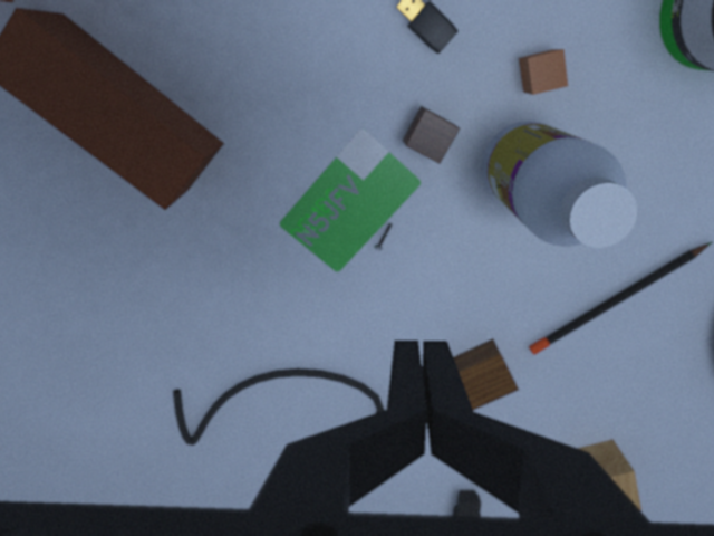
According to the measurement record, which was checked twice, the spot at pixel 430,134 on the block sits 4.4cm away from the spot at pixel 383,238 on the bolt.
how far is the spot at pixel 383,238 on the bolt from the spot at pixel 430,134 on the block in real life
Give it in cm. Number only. 4.4
